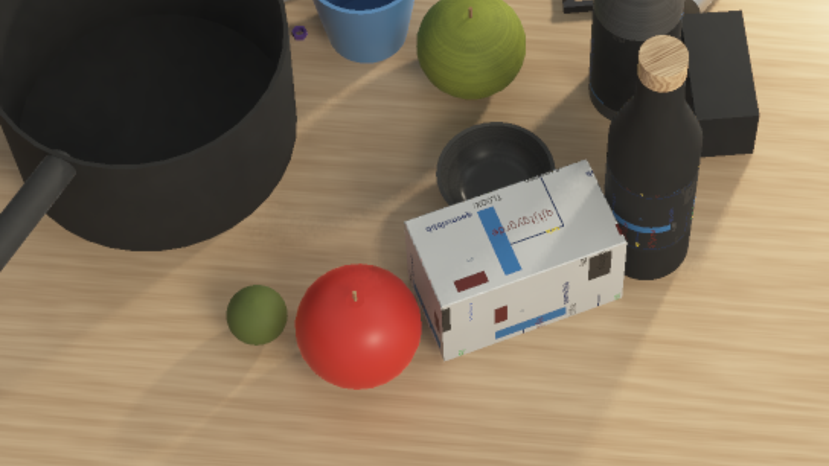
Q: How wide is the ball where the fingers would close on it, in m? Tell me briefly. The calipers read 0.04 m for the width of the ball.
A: The width of the ball is 0.04 m.
